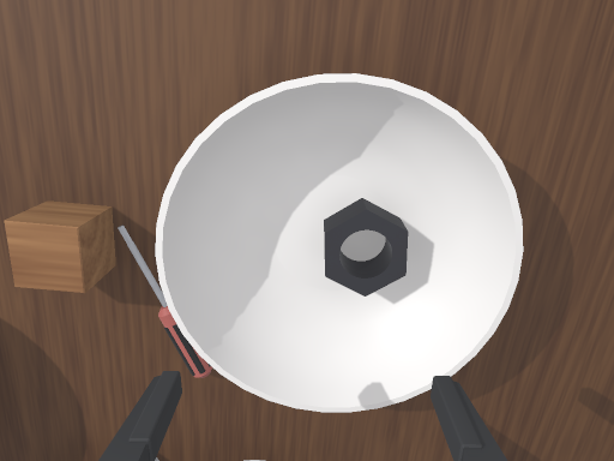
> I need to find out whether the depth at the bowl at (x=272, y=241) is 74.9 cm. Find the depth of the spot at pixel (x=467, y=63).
19.2 cm
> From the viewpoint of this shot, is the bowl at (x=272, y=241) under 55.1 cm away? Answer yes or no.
yes
